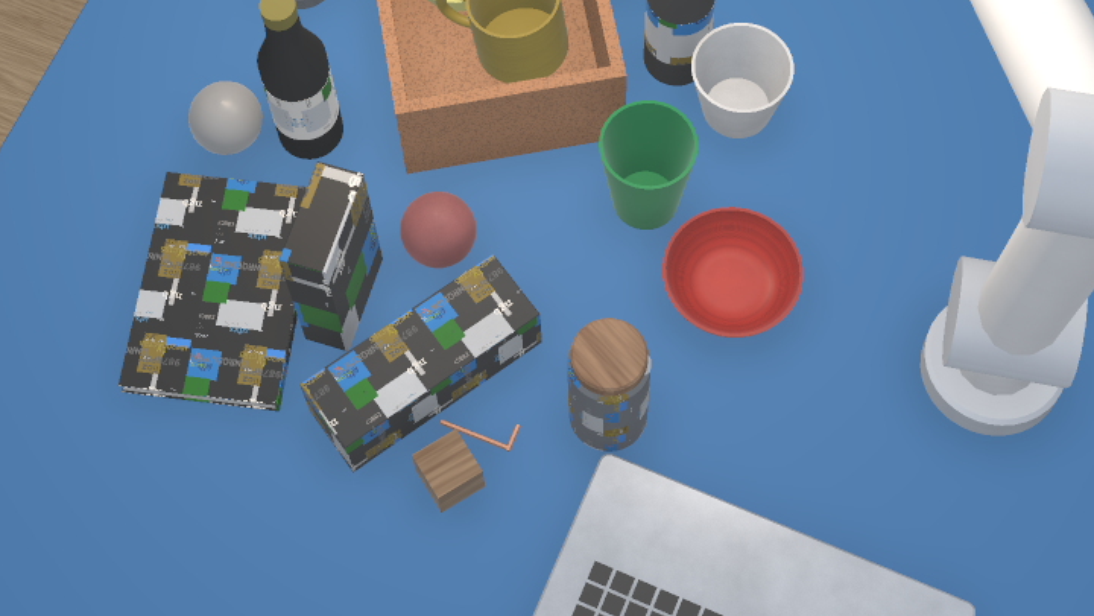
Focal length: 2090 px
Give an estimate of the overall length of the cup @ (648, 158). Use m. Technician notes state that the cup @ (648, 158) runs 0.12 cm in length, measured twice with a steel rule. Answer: I think there's been a mix-up: it looks like 0.12 m, not 0.12 cm.
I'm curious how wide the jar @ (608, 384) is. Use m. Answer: 0.06 m
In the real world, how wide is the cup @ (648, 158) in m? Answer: 0.08 m
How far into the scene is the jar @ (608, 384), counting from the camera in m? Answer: 1.63 m
